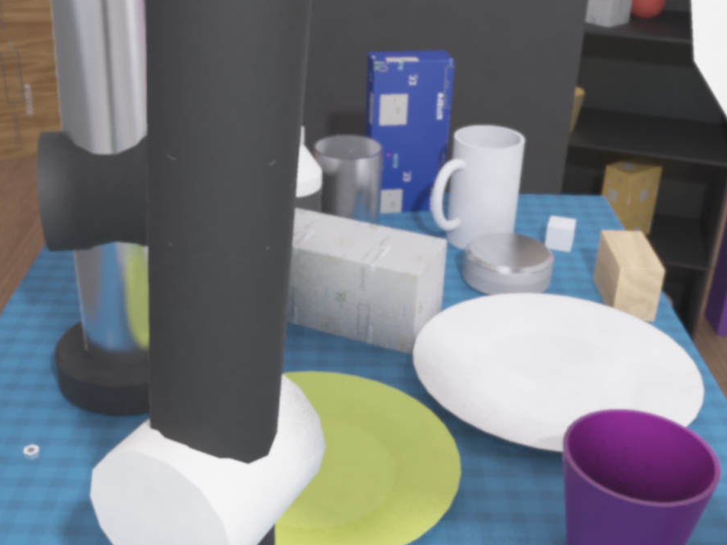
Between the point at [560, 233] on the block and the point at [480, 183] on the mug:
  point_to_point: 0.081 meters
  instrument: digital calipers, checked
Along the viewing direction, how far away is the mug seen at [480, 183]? 0.726 meters.
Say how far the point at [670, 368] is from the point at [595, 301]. 0.102 meters.
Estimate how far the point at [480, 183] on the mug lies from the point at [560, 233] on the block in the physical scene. 0.081 meters.
